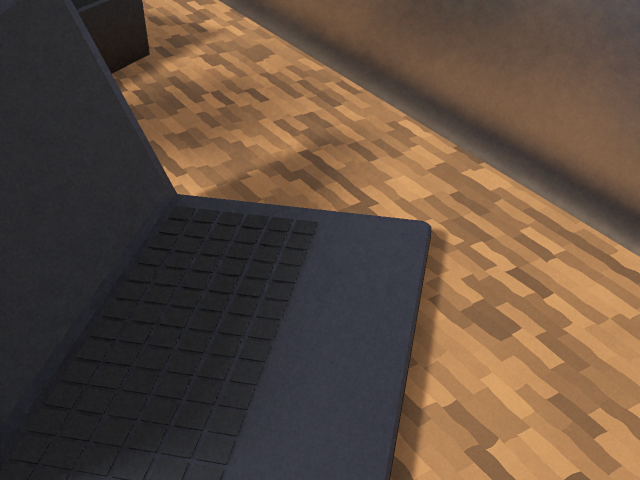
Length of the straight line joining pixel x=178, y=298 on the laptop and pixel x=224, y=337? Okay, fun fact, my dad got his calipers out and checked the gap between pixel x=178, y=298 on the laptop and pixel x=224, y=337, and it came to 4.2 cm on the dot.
4.2 cm, as you mentioned.
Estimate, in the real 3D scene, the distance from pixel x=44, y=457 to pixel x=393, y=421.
It comes to 15.4 cm.
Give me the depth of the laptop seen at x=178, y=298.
42.7 cm from the camera.
